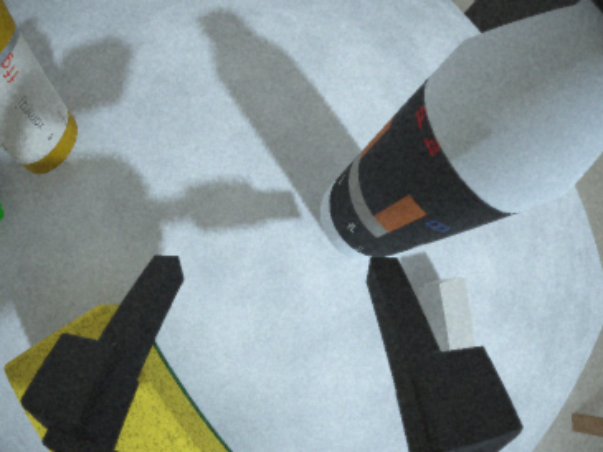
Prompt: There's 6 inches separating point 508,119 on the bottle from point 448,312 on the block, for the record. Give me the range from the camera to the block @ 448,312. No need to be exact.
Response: 7 inches

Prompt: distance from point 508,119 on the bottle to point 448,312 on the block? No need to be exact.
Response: 6 inches

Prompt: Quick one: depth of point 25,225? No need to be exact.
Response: 6 inches

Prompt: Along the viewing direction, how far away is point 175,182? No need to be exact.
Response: 7 inches

